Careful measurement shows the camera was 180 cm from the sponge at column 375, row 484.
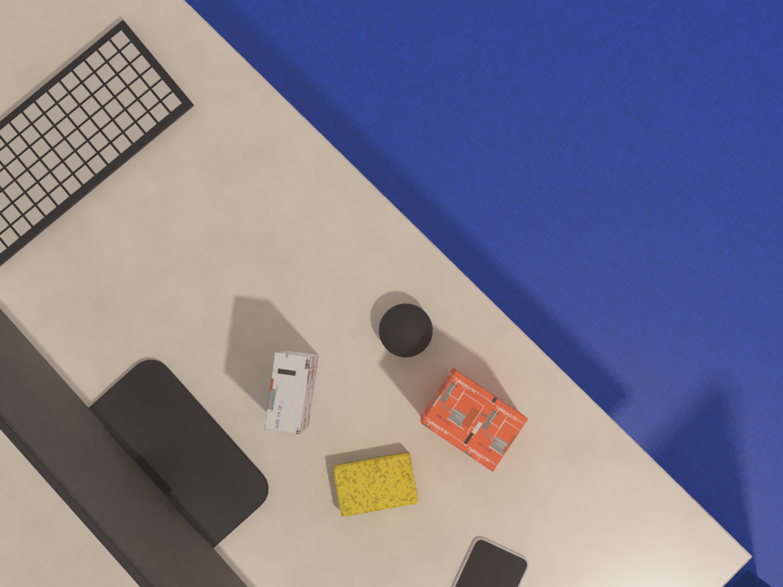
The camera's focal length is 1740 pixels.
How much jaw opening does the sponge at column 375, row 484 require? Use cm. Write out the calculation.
Depth ≈ 180.0 cm (from the question)
Endpoints: (370, 459), (380, 510)
Apparent size = √((380 − 370)² + (510 − 459)²) = 52 px
Actual size = depth × apparent size ÷ focal length = 180.0 × 52 ÷ 1740 = 5.4 cm
